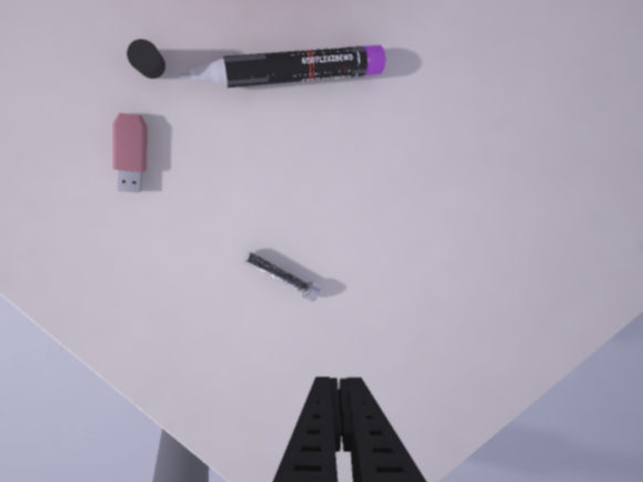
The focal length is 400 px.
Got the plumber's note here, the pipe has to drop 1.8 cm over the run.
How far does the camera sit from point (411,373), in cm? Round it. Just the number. 31
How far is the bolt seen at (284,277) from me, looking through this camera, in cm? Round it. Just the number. 25
